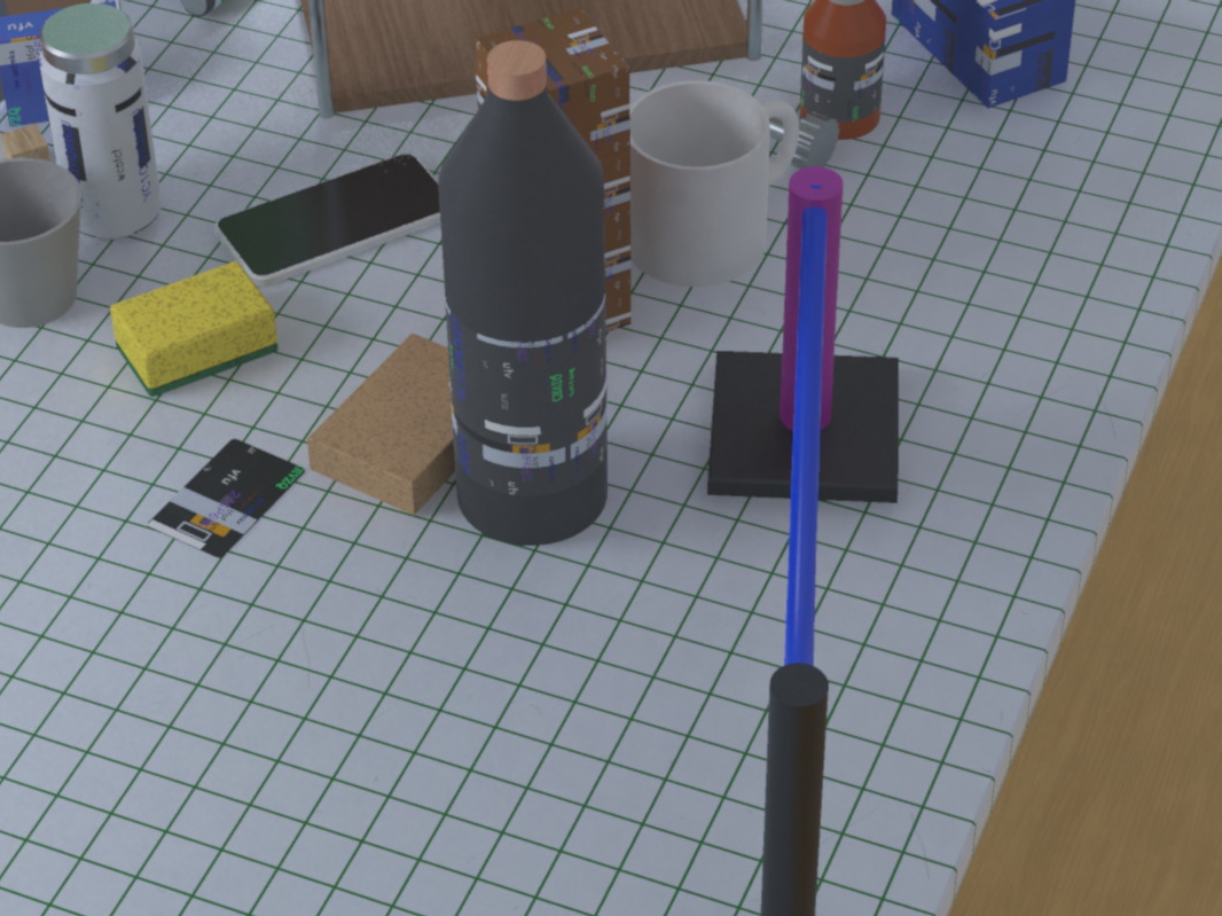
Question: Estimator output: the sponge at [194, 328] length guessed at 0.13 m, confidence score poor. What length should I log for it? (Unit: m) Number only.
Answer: 0.09

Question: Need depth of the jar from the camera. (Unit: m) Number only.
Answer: 1.92

